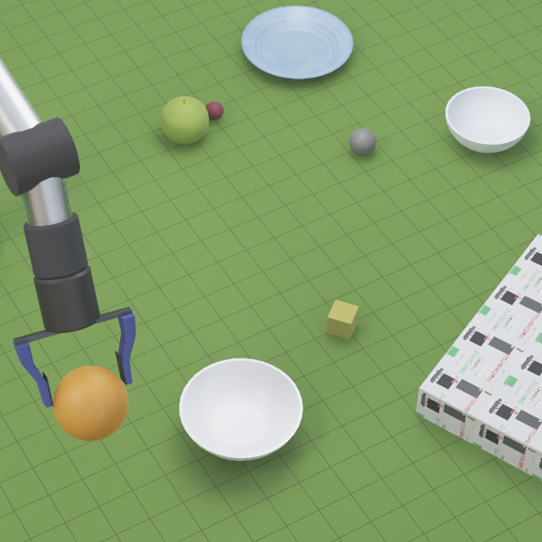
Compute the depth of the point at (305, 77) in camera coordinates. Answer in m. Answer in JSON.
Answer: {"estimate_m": 2.46}
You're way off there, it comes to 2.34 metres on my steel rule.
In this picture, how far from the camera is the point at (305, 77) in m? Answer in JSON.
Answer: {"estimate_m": 2.34}
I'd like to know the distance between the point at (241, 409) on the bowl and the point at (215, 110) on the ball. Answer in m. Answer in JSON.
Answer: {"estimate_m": 0.51}
